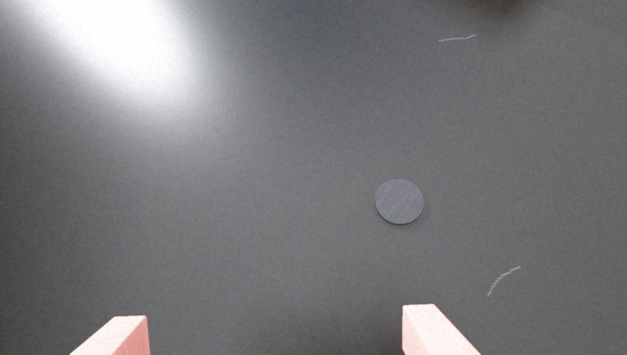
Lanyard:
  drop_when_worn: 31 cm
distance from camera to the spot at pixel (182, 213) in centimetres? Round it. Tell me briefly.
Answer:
I'd estimate 17 cm.
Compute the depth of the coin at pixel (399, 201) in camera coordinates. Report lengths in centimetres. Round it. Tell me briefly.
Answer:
Somewhere near 15 cm.
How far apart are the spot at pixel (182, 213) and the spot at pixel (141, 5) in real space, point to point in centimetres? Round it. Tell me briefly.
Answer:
That's roughly 17 cm.
